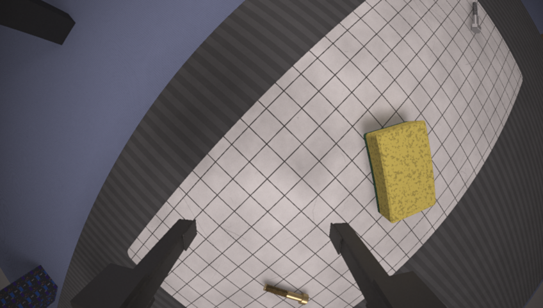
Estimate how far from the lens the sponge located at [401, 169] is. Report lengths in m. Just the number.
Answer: 0.196
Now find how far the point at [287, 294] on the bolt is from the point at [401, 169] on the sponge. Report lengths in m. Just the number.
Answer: 0.192
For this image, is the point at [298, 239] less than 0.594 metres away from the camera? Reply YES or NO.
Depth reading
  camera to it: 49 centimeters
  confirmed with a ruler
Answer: YES
